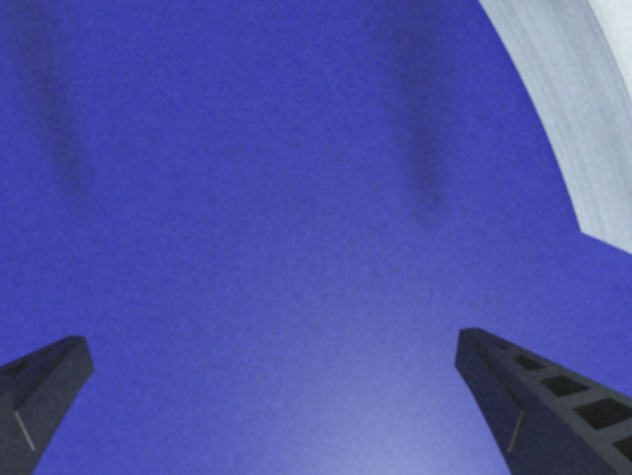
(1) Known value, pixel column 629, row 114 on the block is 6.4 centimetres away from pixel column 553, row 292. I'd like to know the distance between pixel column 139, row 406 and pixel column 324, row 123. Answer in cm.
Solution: roughly 10.7 centimetres
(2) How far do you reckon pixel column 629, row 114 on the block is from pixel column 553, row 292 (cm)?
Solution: 6.4 centimetres
